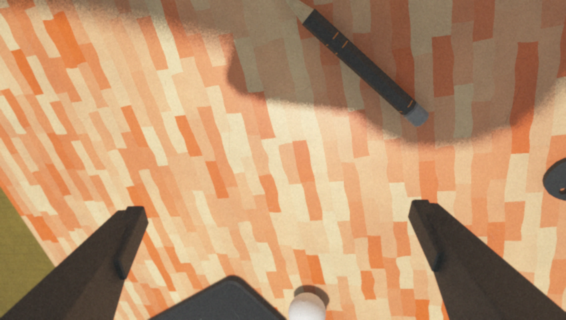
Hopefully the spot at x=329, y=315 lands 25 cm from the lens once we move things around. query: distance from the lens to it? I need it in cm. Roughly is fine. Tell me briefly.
30 cm or so.
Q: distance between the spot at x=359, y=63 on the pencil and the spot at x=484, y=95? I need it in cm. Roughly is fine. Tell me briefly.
About 7 cm.
